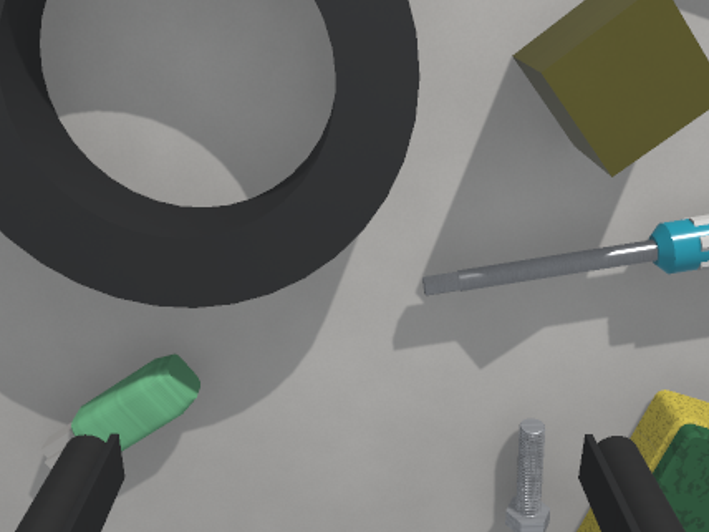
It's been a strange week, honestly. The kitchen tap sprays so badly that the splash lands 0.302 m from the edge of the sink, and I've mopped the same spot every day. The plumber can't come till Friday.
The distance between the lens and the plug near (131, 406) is 0.209 m.
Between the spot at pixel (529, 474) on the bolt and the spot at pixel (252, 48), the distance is 0.151 m.
